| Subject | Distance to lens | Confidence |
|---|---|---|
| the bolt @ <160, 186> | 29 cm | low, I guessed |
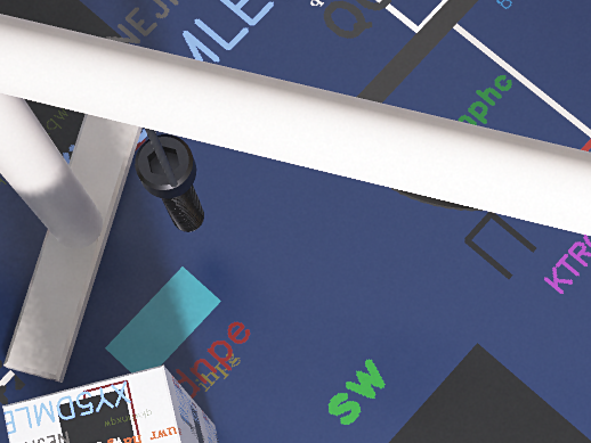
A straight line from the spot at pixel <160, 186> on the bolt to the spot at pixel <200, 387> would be 16 cm long.
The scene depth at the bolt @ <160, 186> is 57 cm.
